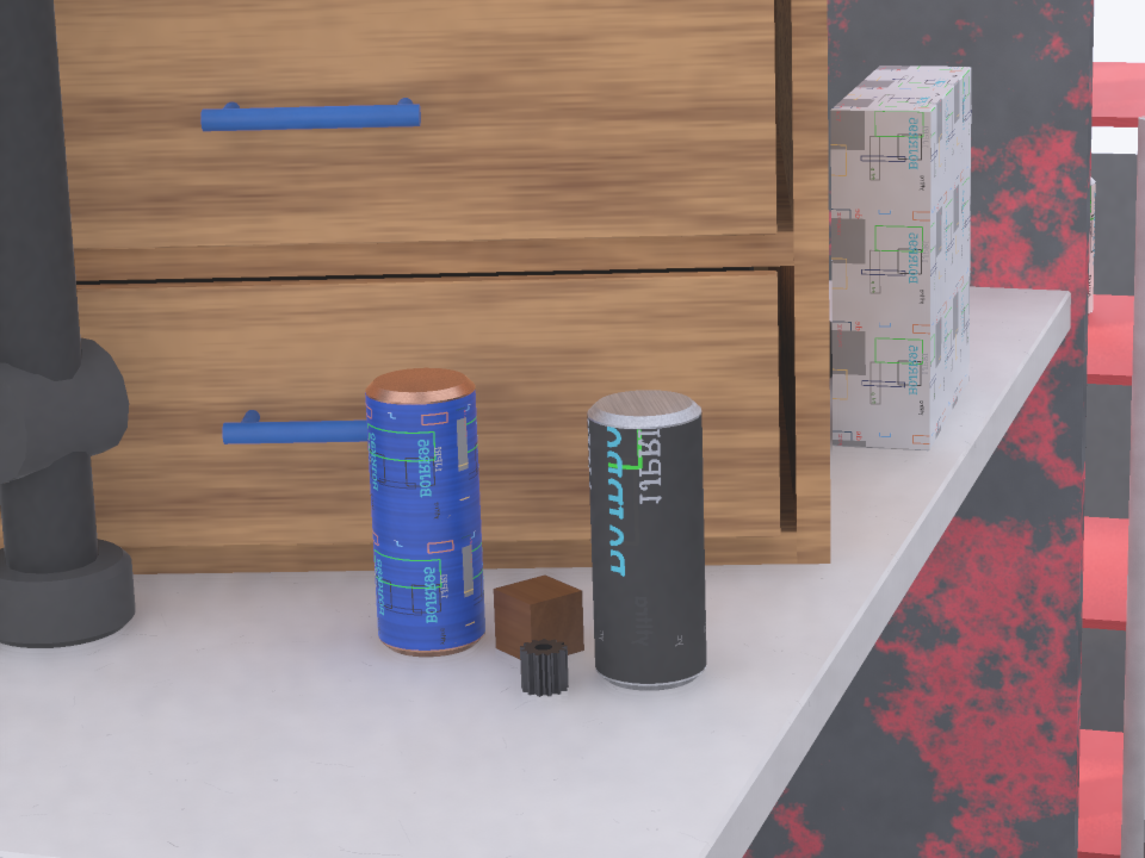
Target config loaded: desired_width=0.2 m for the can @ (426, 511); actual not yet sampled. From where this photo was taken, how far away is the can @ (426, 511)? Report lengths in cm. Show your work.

True span ≈ 5.2 cm
Opposite edges: (372, 514), (480, 510)
Span in the image = √((480 - 372)² + (514 - 510)²) = 108 px
Focal length ≈ 2850 px
Depth = focal length × true span / span in the image = 2850 × 5.2 / 108 = 137.2 cm
